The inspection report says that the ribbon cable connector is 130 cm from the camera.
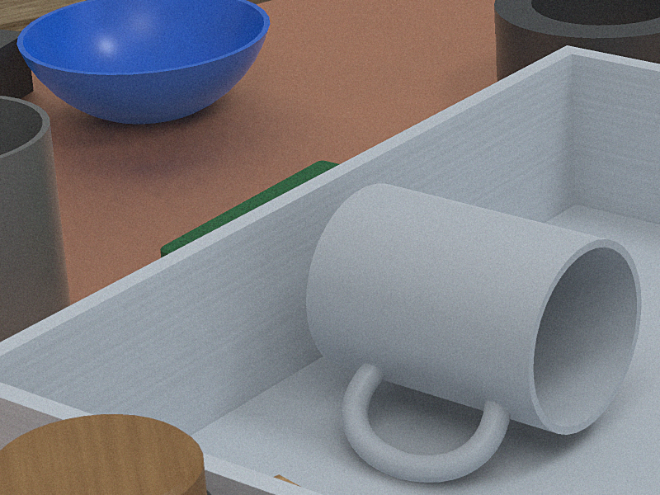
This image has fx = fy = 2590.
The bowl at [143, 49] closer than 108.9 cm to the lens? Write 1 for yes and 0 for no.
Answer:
0
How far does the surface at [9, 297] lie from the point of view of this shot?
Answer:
105.6 cm
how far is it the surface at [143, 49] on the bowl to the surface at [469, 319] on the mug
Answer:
48 cm
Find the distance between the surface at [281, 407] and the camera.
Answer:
100.3 cm
